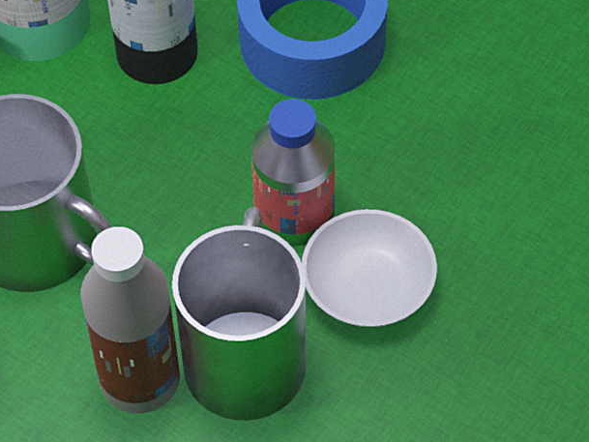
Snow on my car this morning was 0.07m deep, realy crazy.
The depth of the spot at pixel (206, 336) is 1.176m.
